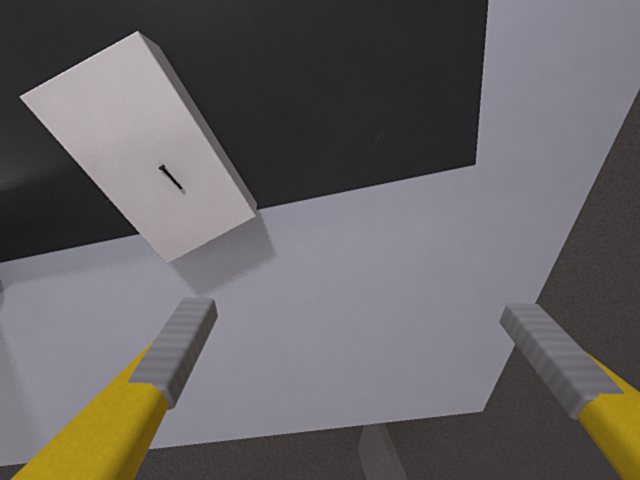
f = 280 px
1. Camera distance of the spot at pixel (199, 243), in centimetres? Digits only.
23.5
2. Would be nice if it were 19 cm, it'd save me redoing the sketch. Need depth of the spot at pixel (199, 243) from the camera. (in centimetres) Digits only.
23.5
